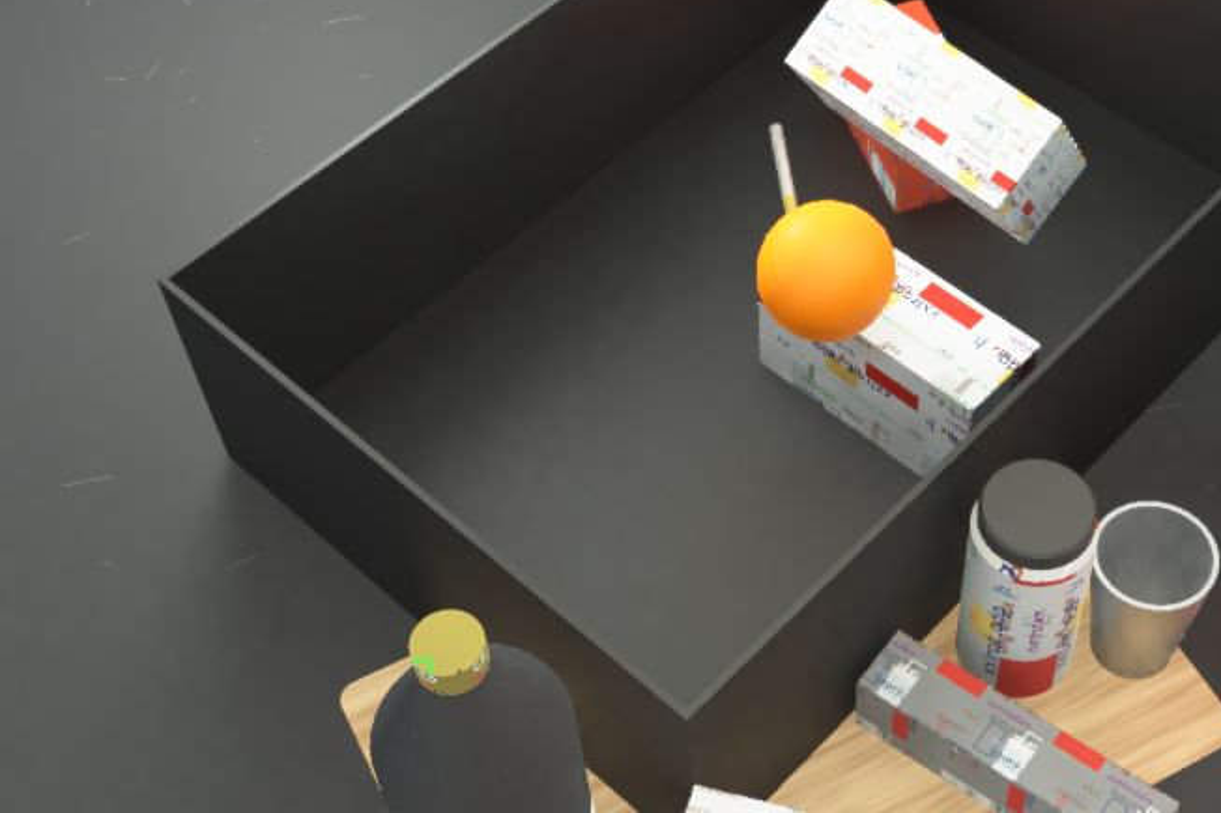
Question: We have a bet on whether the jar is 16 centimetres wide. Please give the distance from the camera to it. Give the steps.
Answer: Physical span ≈ 6.3 cm
Opposite edges: (965, 565), (1084, 589)
Span in the image = √((1084 − 965)² + (589 − 565)²) = 121 px
Focal length ≈ 1990 px
Distance from the camera = focal length × physical span / span in the image = 1990 × 6.3 / 121 = 103.6 cm
